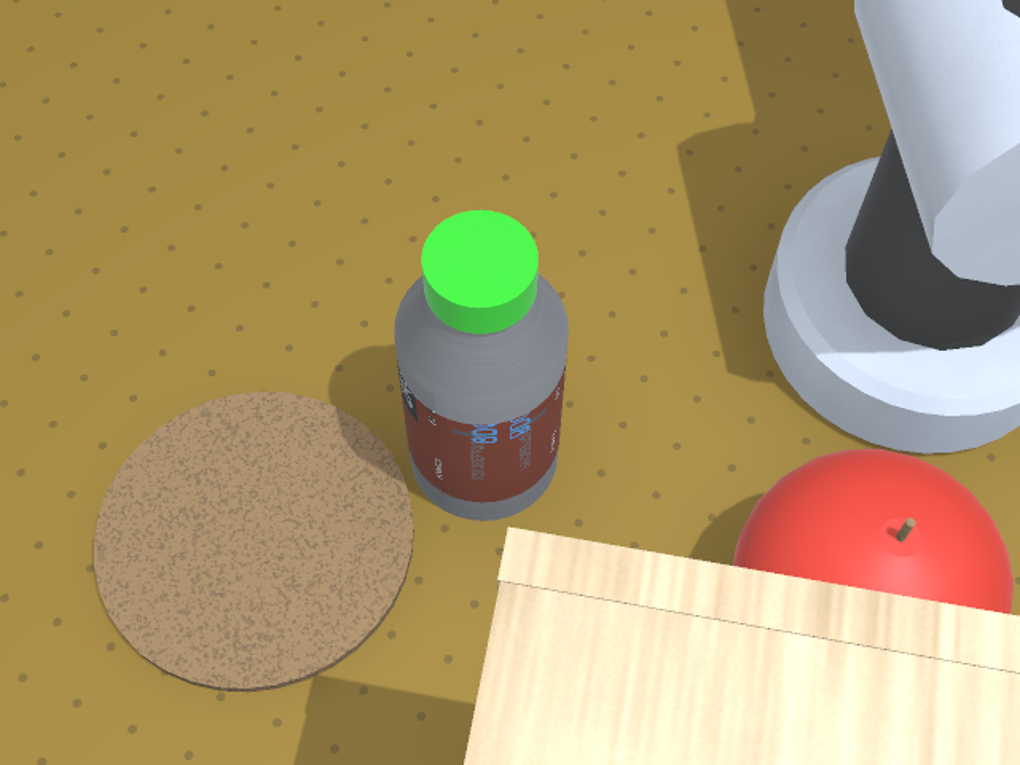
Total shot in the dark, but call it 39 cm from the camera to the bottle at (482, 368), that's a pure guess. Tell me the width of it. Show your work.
Depth ≈ 38.6 cm
Opposite edges: (399, 365), (564, 365)
Span in pixels = 564 - 399 = 165 px
Focal length ≈ 1400 px
Real span = depth · span in pixels / focal length = 38.6 · 165 / 1400 = 4.5 cm
